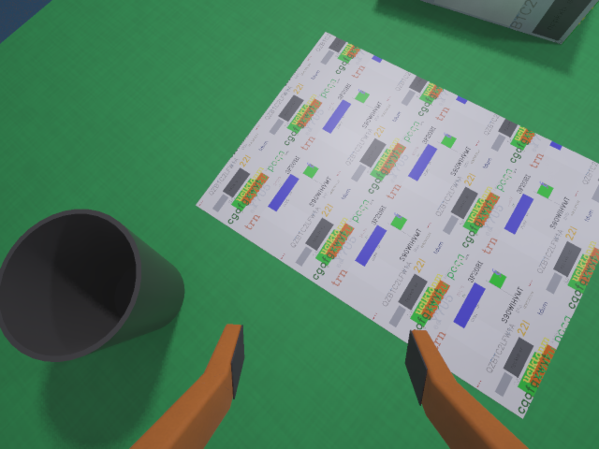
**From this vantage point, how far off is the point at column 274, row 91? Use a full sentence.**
The range from the camera to the point at column 274, row 91 is 0.337 m.

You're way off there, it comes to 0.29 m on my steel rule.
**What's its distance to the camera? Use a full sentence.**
The camera sees the point at column 274, row 91 at a depth of 0.29 m.

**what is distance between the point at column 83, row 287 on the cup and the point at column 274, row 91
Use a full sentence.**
Going straight from the point at column 83, row 287 on the cup to the point at column 274, row 91 covers 0.198 m.

